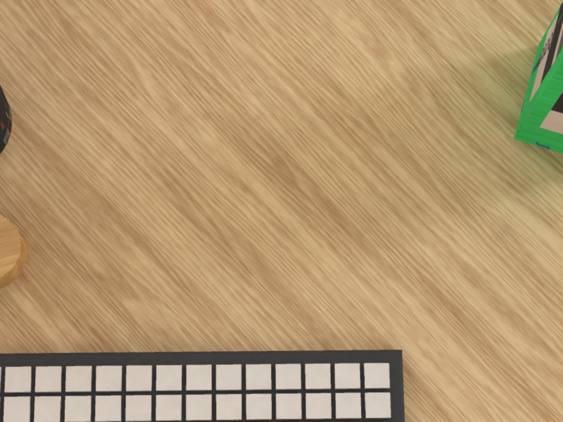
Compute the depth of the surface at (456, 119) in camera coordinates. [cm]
It's about 95.8 cm away.

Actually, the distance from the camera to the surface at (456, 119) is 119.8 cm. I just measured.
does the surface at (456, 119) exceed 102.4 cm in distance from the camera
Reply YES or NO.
YES

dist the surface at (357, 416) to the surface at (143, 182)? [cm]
Straight line: 26.6 cm.

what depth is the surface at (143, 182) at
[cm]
117.1 cm.

